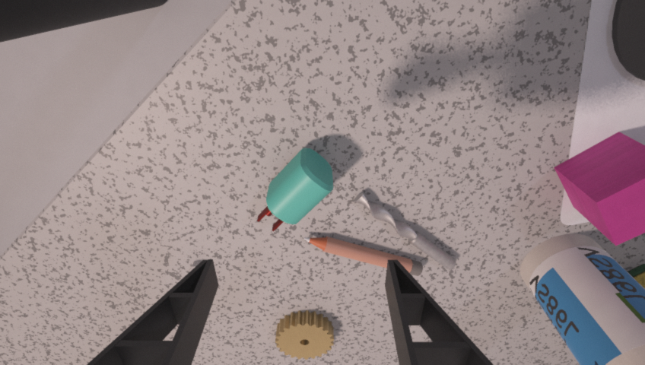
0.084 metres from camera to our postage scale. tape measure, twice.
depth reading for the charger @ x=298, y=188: 0.21 metres.
